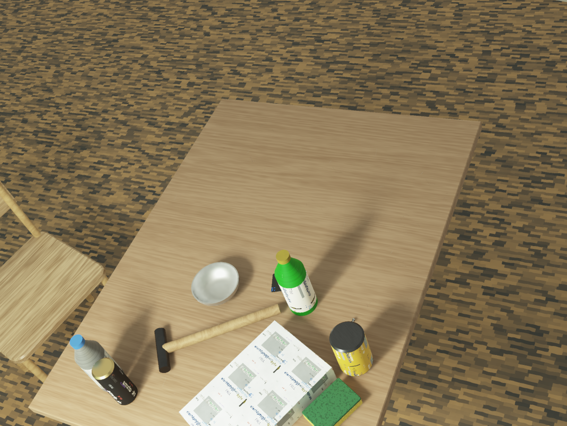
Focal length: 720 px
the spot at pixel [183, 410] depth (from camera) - 1.53m
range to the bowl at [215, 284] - 1.8m
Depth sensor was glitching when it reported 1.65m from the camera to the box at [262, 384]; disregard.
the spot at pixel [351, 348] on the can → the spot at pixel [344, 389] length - 0.1m
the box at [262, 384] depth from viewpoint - 1.52m
